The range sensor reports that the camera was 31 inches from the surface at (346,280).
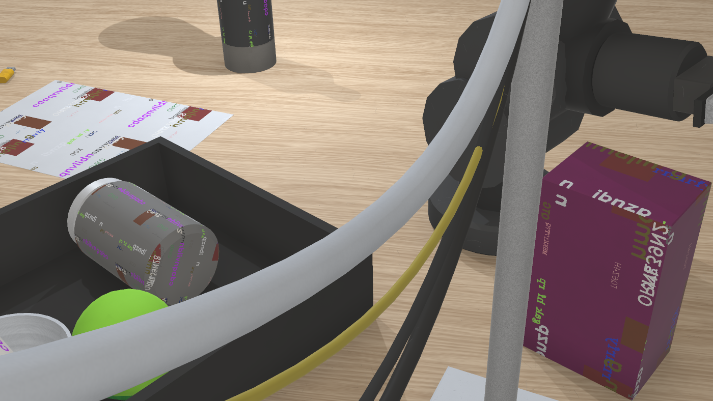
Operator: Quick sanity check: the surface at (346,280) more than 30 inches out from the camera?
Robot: Yes.
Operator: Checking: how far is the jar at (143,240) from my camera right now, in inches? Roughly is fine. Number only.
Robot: 32
